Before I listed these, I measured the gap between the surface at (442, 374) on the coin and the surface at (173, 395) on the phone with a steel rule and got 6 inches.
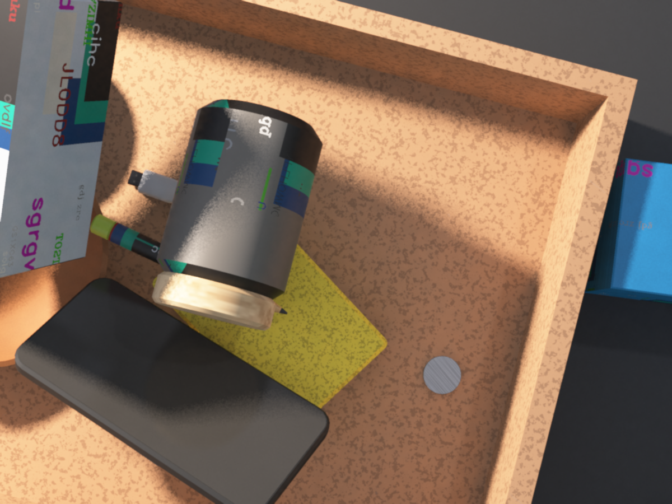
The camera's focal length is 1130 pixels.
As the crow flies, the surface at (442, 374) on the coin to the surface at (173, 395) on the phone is 6 inches.
